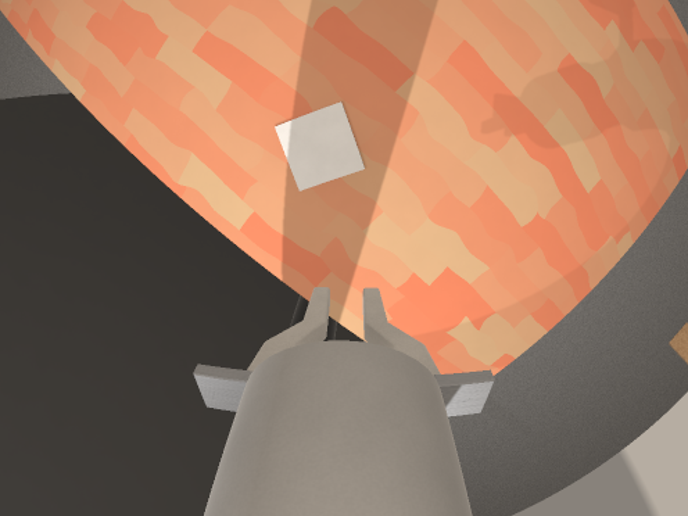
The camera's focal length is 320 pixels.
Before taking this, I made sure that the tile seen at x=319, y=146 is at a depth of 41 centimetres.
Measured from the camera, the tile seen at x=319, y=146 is 41 centimetres away.
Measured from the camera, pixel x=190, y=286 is 77 centimetres away.
